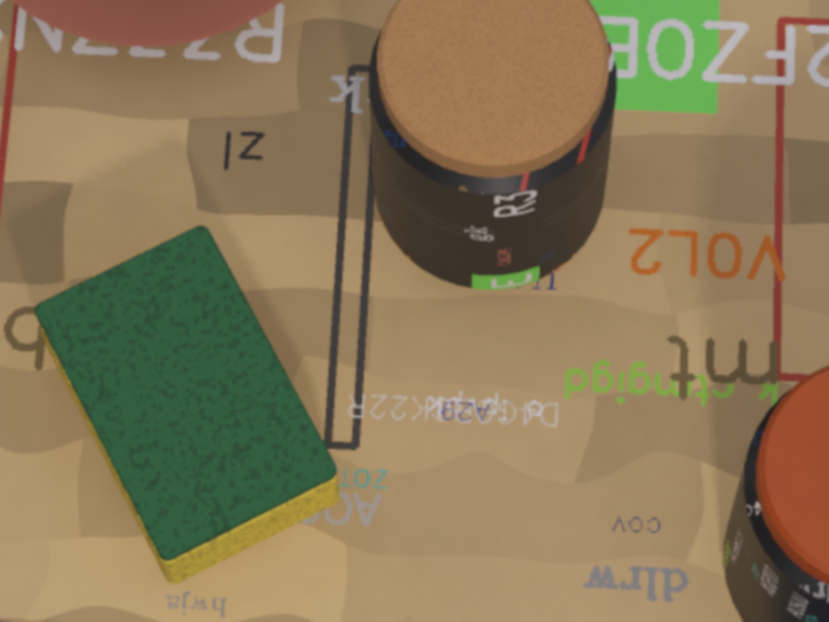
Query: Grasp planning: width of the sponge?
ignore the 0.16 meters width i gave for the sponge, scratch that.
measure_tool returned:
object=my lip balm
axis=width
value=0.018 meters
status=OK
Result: The sponge: about 0.073 meters.
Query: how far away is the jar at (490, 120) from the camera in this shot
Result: The camera is 1.174 meters from the jar at (490, 120).
